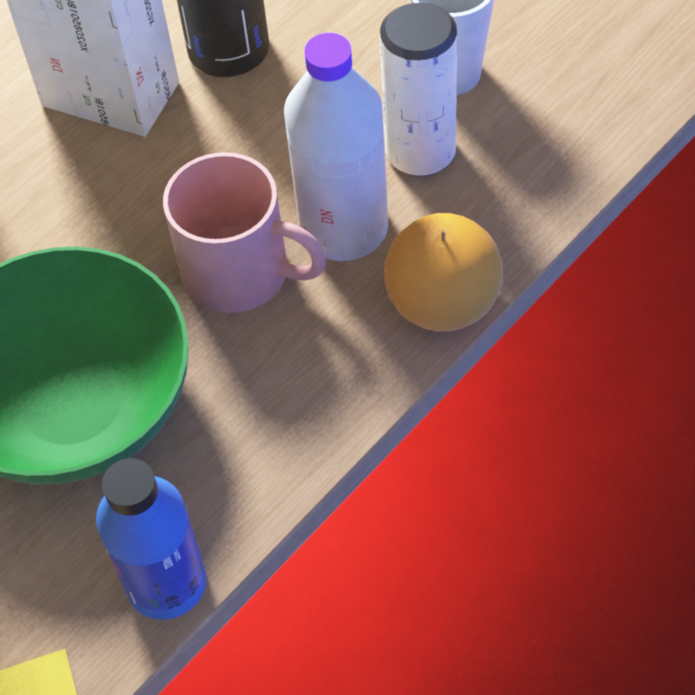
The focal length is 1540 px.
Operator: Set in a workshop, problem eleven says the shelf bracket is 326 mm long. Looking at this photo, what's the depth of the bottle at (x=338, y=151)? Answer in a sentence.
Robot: The camera sees the bottle at (x=338, y=151) at a depth of 1009 mm.
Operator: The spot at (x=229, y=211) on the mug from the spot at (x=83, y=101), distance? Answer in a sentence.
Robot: The direct distance between the spot at (x=229, y=211) on the mug and the spot at (x=83, y=101) works out to 161 mm.
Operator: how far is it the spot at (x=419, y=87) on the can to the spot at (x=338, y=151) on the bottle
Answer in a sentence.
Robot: A straight line from the spot at (x=419, y=87) on the can to the spot at (x=338, y=151) on the bottle would be 93 mm long.
